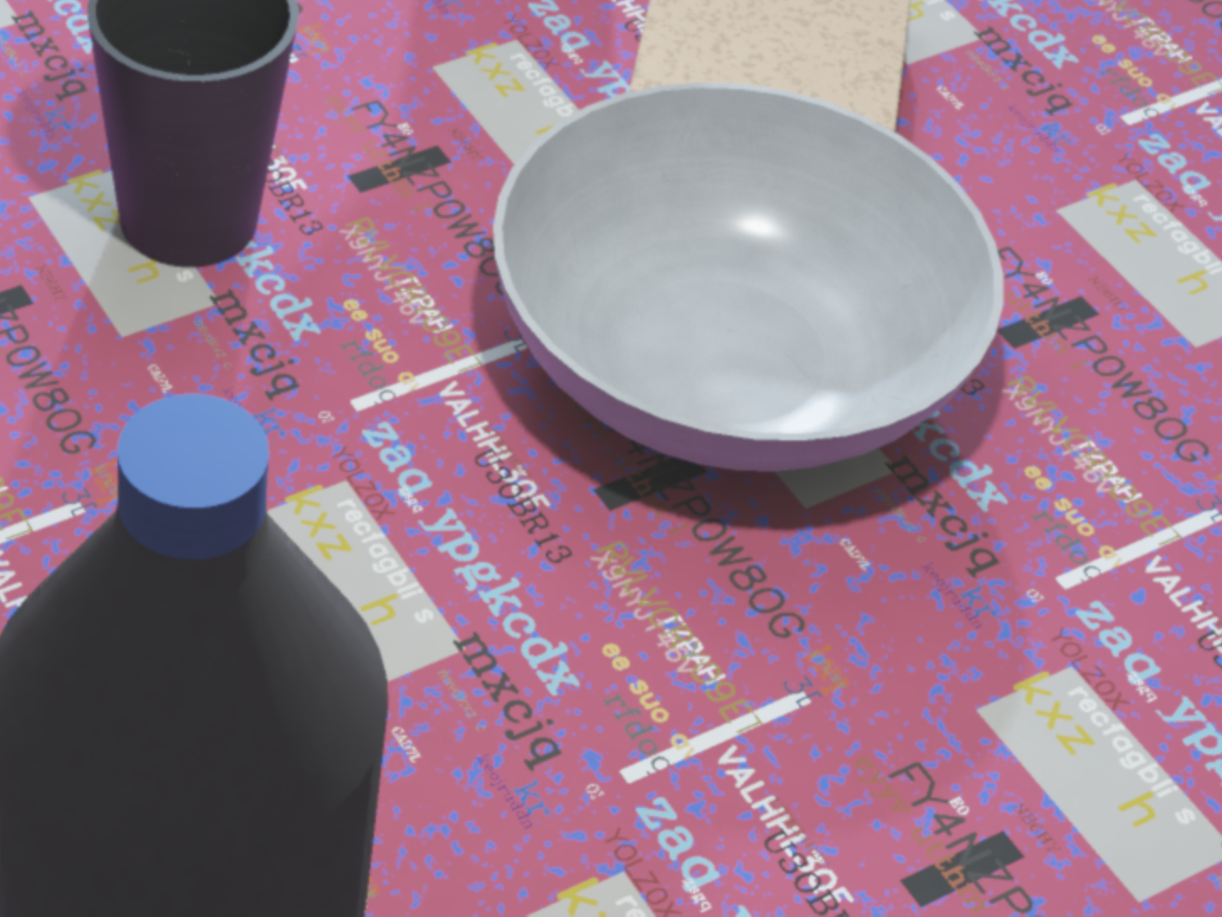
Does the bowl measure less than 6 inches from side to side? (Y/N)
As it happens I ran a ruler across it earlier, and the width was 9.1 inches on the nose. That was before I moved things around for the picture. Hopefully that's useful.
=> N
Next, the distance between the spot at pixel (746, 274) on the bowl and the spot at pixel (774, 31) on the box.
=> It comes to 6.2 inches.
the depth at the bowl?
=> 53.3 inches from the camera.
